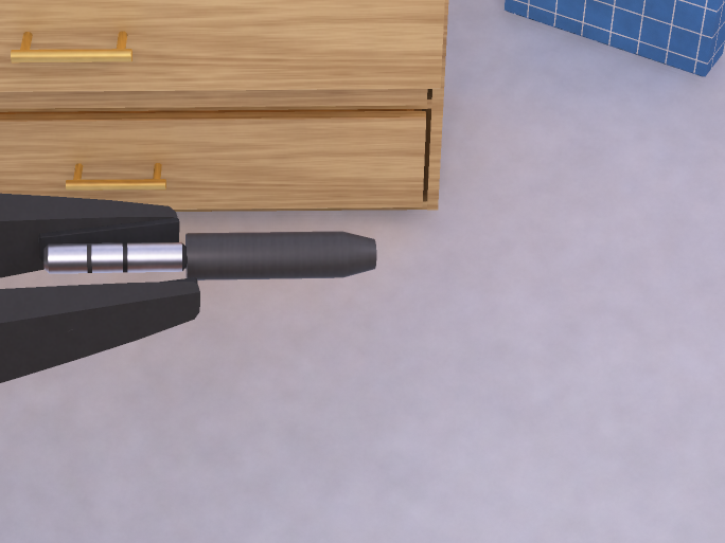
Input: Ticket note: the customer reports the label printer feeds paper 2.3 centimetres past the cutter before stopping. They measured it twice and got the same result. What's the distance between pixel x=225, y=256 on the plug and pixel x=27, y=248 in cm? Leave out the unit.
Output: 4.3
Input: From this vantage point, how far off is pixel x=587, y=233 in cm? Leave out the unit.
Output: 179.5
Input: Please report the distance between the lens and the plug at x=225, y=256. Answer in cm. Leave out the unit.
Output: 36
